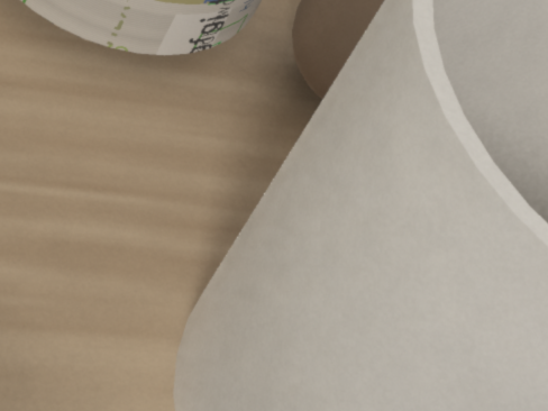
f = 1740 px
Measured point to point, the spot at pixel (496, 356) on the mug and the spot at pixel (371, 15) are 12 centimetres apart.
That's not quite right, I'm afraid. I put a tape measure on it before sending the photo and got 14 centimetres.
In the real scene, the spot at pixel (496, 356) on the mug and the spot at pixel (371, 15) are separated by 14 centimetres, point to point.
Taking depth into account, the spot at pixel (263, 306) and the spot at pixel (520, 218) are 7 centimetres apart.
